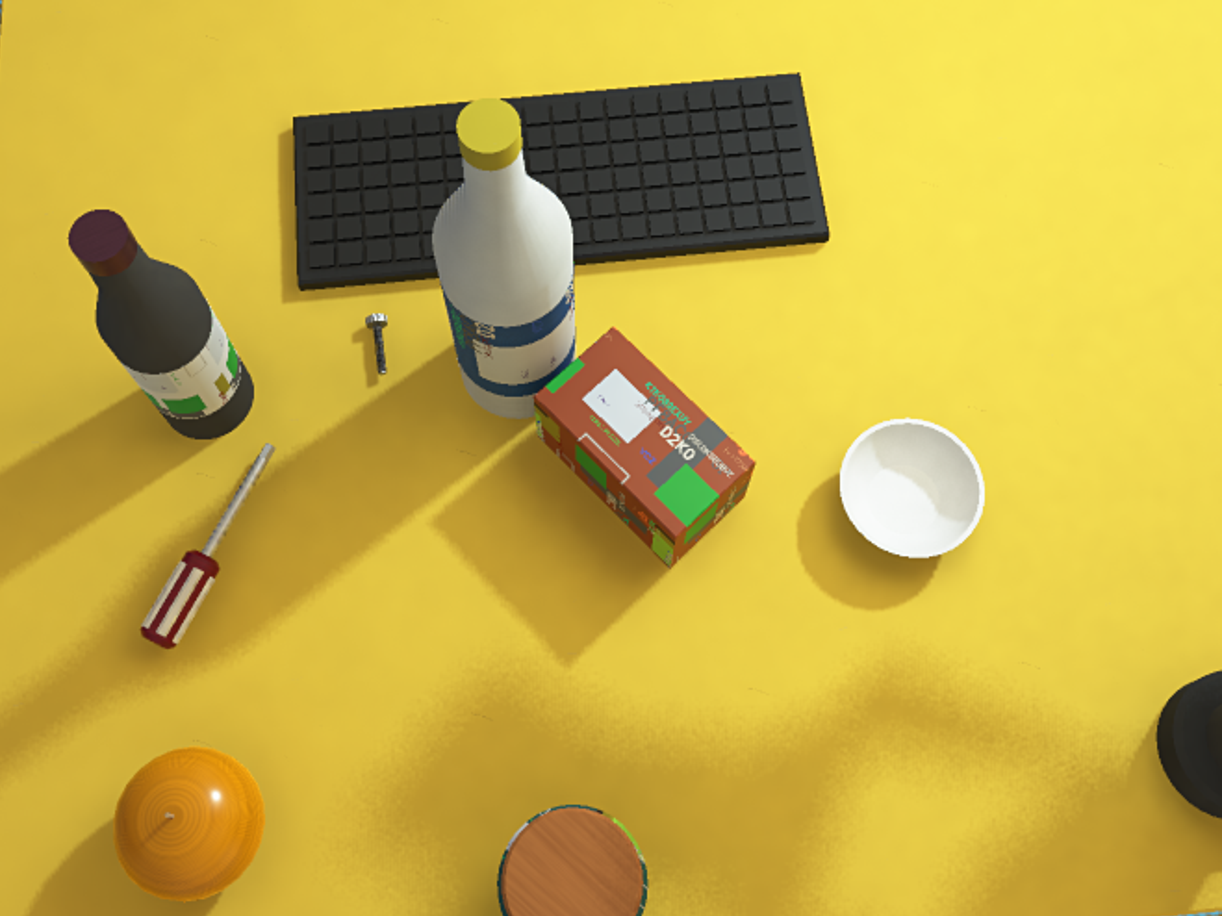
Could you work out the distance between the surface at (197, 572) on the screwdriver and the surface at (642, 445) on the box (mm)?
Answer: Roughly 279 millimeters
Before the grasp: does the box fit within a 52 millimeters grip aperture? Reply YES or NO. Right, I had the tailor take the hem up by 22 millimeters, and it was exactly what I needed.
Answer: NO
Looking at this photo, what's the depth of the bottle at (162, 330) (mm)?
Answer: Roughly 807 millimeters
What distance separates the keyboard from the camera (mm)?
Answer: Roughly 1010 millimeters
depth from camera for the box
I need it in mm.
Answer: Roughly 868 millimeters
